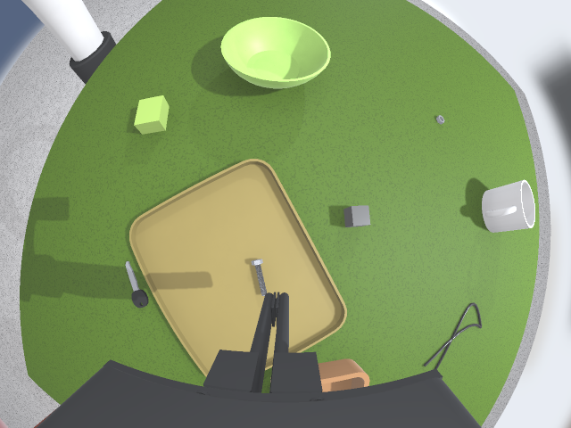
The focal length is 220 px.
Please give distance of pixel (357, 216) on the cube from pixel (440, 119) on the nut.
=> 0.24m
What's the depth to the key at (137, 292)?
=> 0.185m
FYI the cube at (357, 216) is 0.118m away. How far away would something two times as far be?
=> 0.236m
